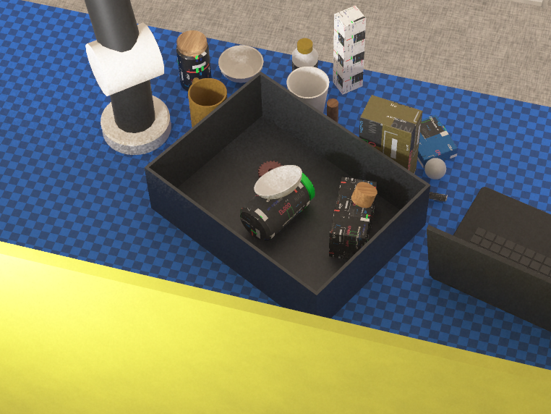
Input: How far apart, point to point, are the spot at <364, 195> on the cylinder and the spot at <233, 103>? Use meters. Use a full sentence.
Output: From the spot at <364, 195> on the cylinder to the spot at <233, 103> it is 0.32 m.
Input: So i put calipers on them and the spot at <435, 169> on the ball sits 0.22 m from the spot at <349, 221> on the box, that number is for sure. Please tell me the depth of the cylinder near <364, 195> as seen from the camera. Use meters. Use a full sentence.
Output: The range from the camera to the cylinder near <364, 195> is 2.17 m.
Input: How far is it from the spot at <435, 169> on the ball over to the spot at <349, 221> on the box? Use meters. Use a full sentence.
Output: Going straight from the spot at <435, 169> on the ball to the spot at <349, 221> on the box covers 0.22 m.
